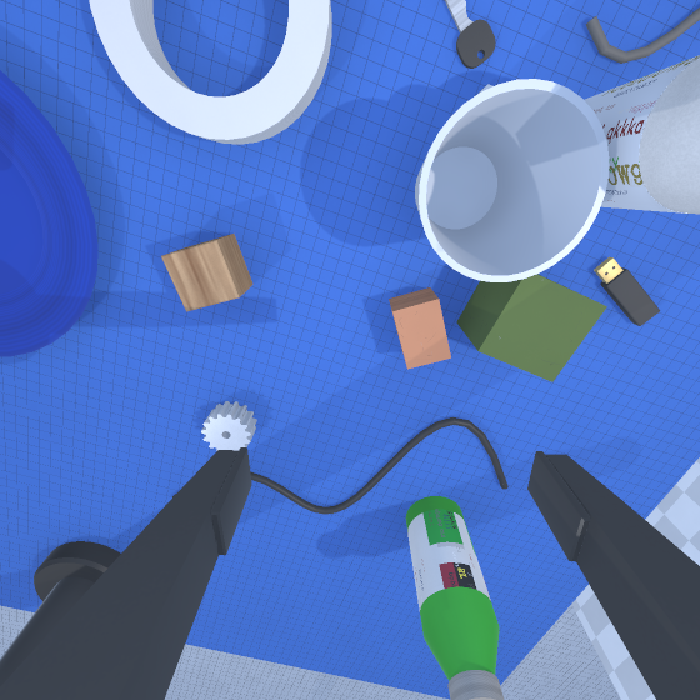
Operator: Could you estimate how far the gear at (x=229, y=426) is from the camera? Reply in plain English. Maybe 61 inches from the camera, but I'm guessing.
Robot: 11.1 inches or so.
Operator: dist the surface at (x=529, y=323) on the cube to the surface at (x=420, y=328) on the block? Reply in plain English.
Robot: 2.4 inches
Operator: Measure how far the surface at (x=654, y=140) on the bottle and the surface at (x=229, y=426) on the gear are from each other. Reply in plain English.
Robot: Straight line: 11 inches.
